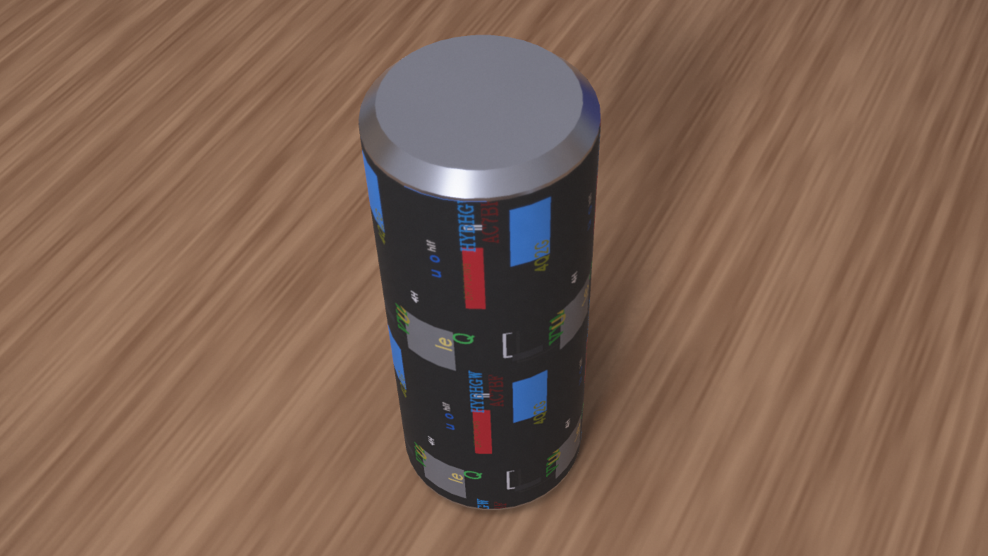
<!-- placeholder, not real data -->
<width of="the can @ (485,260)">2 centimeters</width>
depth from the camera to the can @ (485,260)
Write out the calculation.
Actual size ≈ 5.0 cm
Opposite edges: (383, 287), (592, 257)
Size in the image = √((592 - 383)² + (287 - 257)²) = 211 px
Focal length ≈ 1150 px
Distance from the camera = focal length · actual size / size in the image = 1150 · 5.0 / 211 = 27.3 cm
